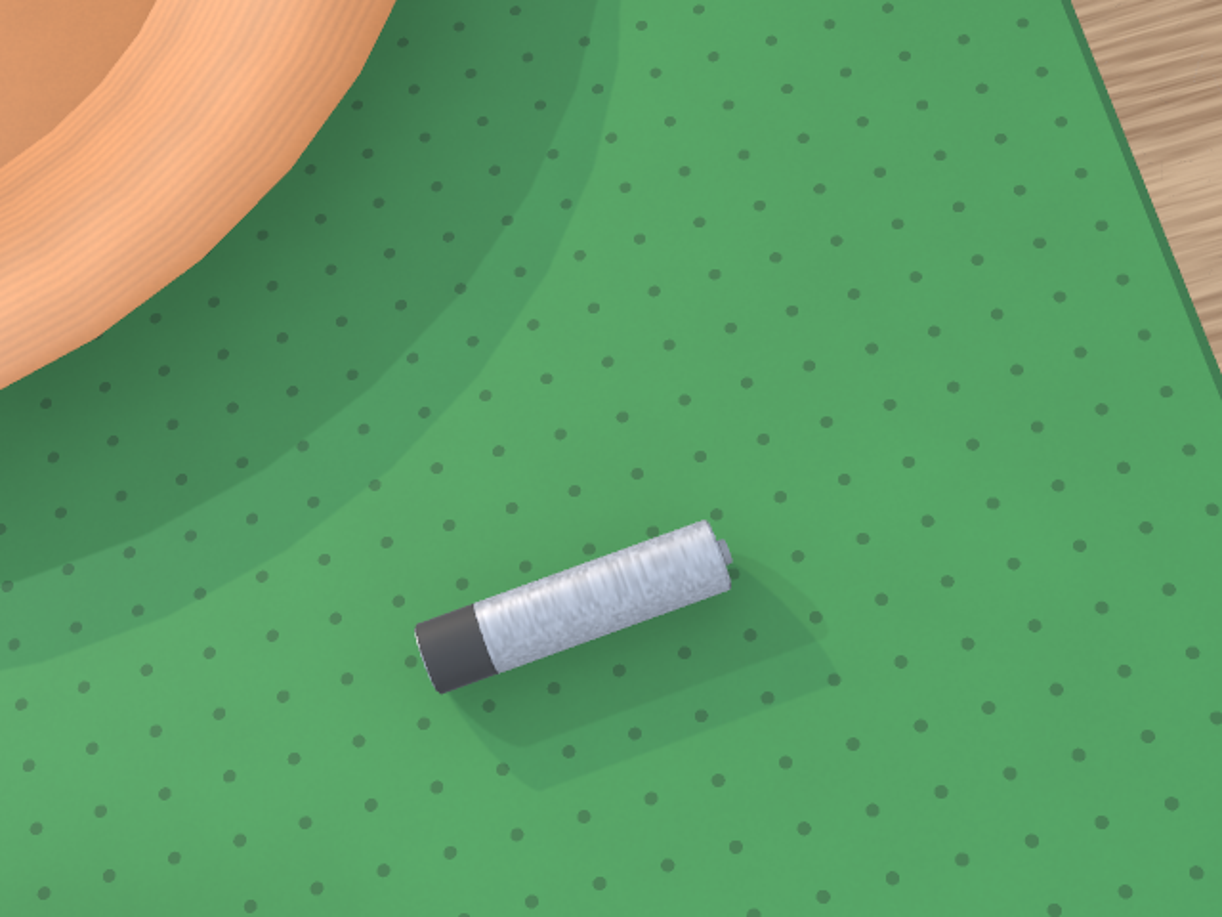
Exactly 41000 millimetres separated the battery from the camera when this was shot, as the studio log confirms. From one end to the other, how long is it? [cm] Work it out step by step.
41000 millimetres can't be right, so I'll go by the picture.
Distance ≈ 29.8 cm
Endpoints: (425, 660), (728, 550)
Span in pixels = √((728 - 425)² + (660 - 550)²) = 322 px
Focal length ≈ 2150 px
Real span = distance · span in pixels / focal length = 29.8 · 322 / 2150 = 4.5 cm
